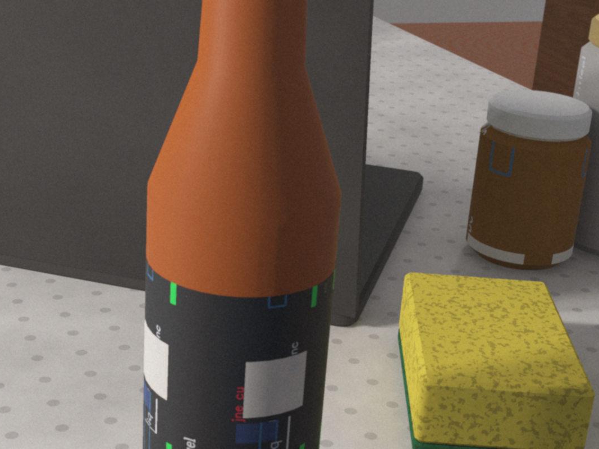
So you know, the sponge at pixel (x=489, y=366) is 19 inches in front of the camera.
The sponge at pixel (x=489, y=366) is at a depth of 19 inches.
